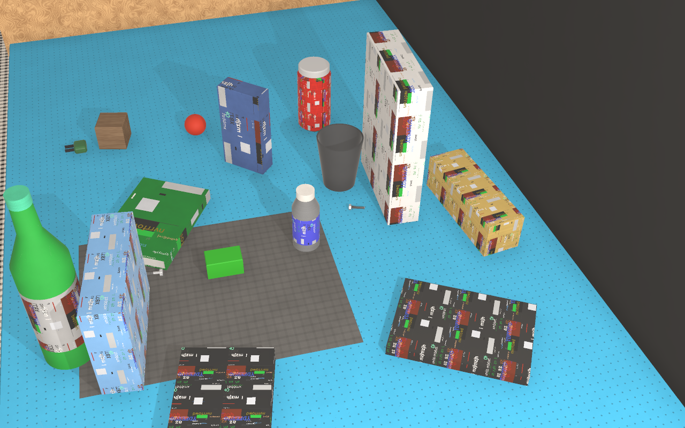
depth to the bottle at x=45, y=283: 96.8 cm
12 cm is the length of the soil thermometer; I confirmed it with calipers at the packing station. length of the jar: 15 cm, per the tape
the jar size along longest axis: 15 cm
